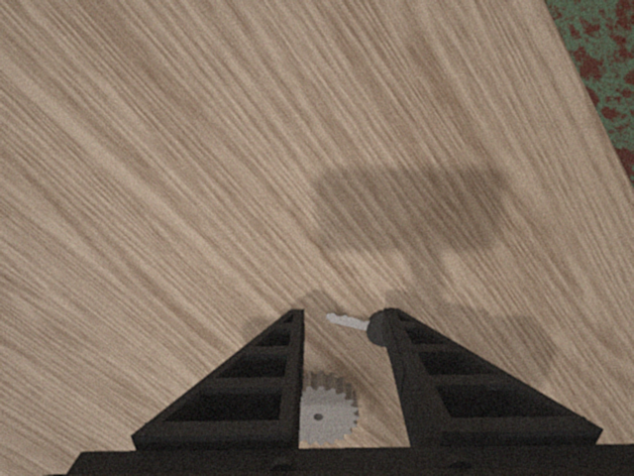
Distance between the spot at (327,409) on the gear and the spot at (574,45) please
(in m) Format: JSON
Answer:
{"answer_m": 0.721}
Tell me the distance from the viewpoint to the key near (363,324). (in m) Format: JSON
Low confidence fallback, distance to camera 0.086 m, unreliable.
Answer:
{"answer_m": 0.155}
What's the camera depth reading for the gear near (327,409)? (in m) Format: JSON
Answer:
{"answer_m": 0.165}
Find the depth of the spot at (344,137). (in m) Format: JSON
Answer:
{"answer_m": 0.126}
